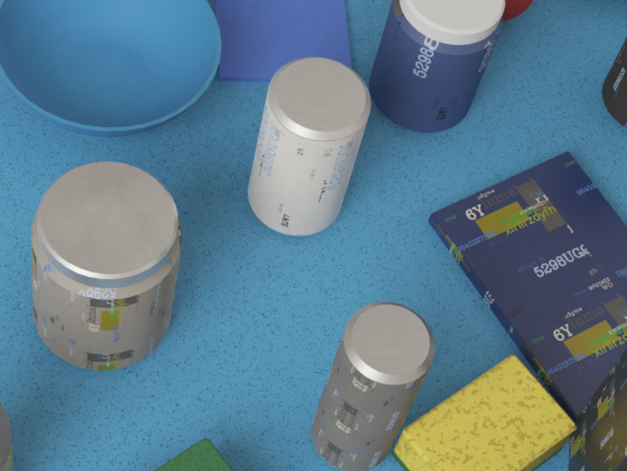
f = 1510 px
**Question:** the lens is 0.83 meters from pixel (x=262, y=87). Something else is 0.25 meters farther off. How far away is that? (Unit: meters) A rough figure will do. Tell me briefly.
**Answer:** That comes to 1.08 meters.

